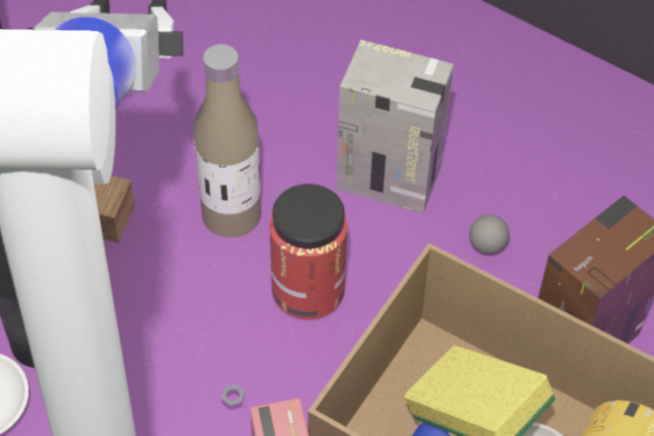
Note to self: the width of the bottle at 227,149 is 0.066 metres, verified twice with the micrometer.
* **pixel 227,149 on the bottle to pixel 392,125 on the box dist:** 0.178 metres
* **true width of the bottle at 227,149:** 0.066 metres
